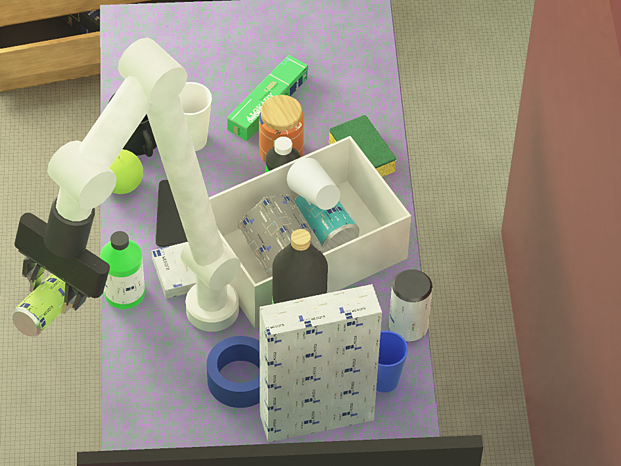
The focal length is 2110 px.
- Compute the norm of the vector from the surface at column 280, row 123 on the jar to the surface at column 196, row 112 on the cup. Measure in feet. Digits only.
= 0.6
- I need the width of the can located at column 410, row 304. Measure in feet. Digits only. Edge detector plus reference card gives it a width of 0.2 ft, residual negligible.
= 0.2
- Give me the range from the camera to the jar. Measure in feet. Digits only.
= 11.2
